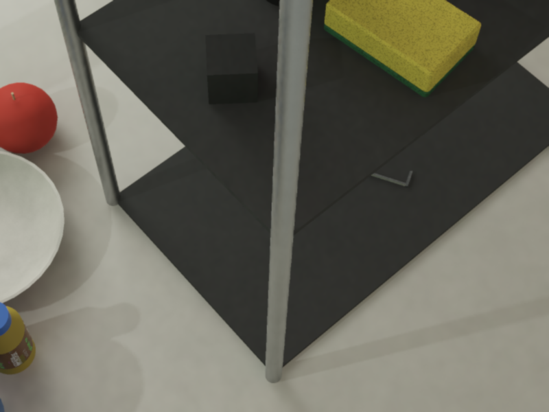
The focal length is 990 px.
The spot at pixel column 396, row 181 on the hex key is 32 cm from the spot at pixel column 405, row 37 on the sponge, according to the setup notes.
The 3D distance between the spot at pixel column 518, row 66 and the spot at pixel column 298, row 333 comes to 42.5 cm.
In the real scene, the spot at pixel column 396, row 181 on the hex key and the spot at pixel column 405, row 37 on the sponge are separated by 32 cm, point to point.
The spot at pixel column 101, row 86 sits 114.2 cm from the camera.
